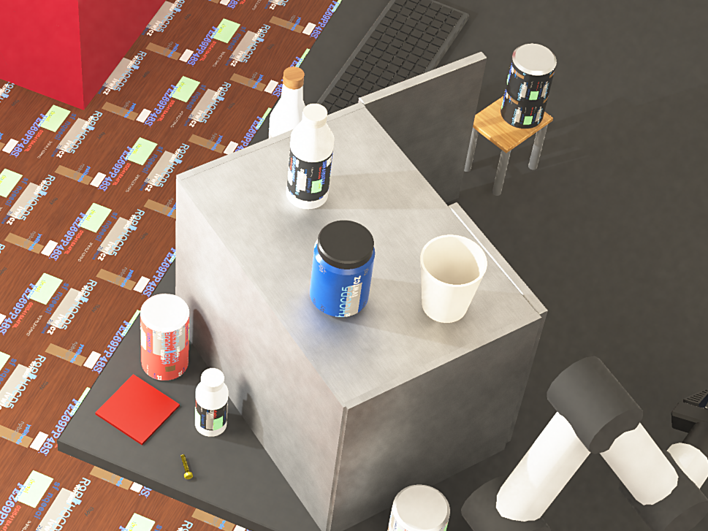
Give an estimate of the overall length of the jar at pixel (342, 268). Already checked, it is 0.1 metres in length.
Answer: 0.1 metres
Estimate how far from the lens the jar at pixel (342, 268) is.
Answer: 1.71 metres
